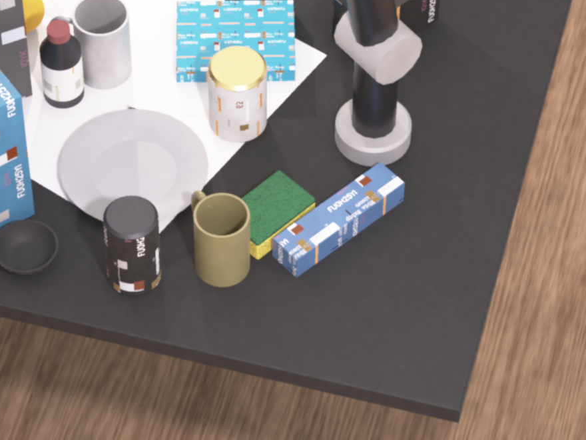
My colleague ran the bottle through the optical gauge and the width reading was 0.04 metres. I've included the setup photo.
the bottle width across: 0.04 metres
